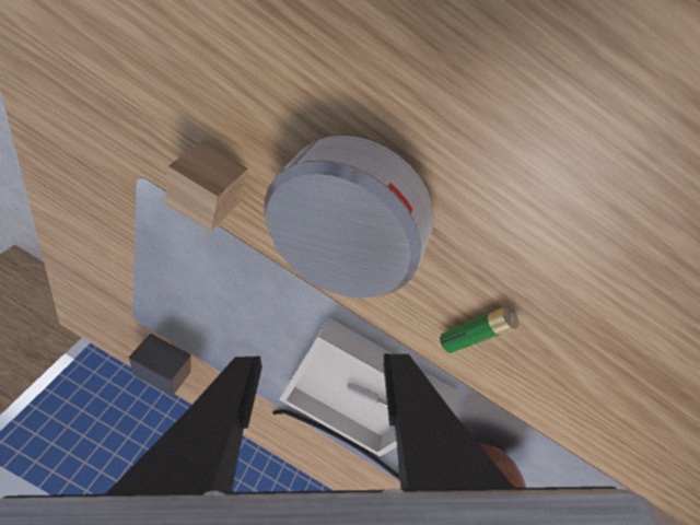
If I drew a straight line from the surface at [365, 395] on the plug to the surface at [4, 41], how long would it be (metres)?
0.347

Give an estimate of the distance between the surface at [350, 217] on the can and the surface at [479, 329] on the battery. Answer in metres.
0.109

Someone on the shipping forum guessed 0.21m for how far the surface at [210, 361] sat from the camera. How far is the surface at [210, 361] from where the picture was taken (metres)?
0.445

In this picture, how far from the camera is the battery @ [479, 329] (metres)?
0.236

